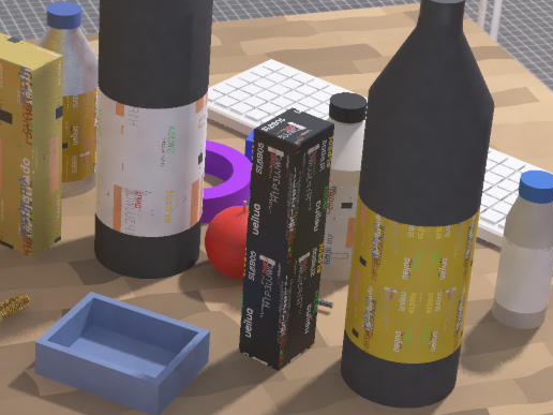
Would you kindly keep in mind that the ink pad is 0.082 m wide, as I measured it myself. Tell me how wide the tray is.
That'd be about 0.113 m.
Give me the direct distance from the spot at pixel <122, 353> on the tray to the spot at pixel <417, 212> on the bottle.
About 0.264 m, straight-line.
